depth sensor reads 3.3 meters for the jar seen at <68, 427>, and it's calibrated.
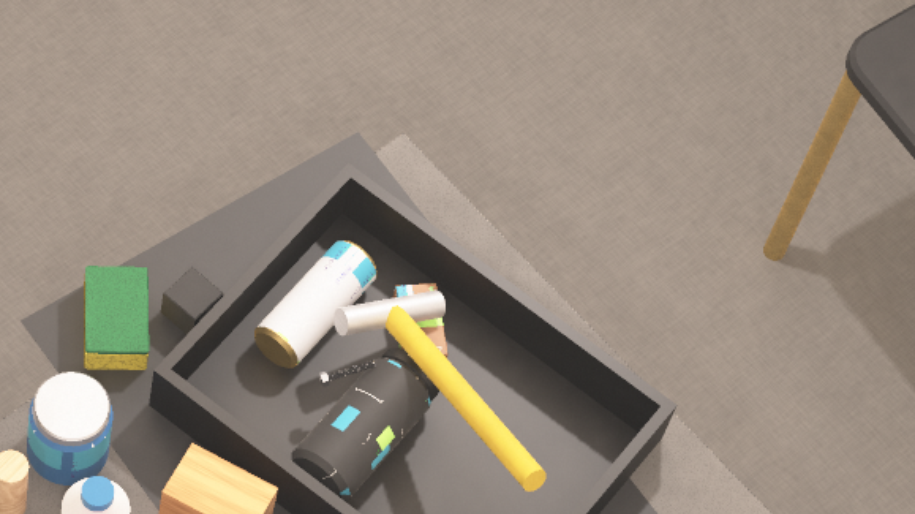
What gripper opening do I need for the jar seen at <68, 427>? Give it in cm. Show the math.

Distance = 330.0 cm (given)
Endpoints: (29, 428), (111, 428)
Size in the image = 111 - 29 = 82 px
Focal length ~ 3380 px
True size = distance * size in the image / focal length = 330.0 * 82 / 3380 = 8.0 cm
